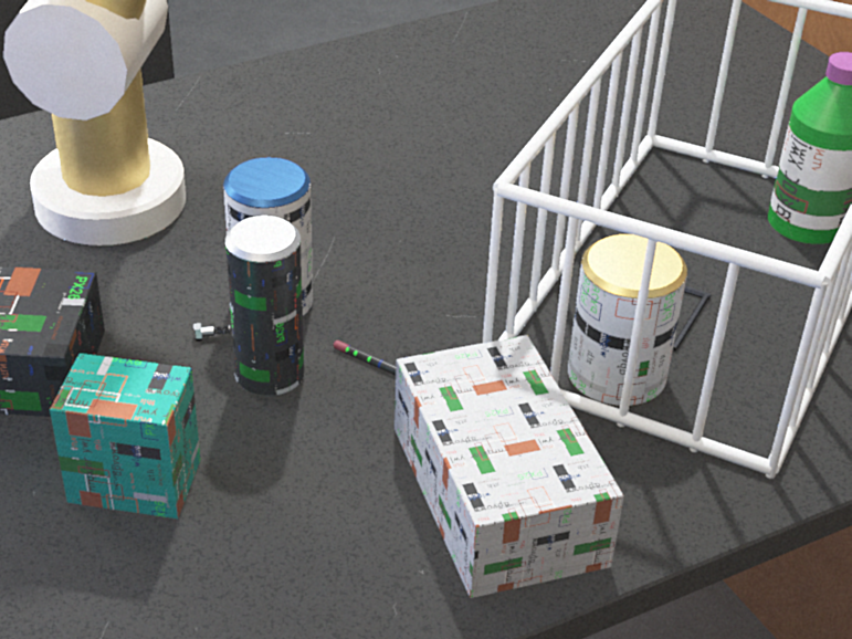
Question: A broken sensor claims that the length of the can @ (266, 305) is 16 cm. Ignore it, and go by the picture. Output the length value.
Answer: Around 13.9 cm

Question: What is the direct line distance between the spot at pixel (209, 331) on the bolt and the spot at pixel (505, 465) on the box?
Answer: Around 30.4 cm

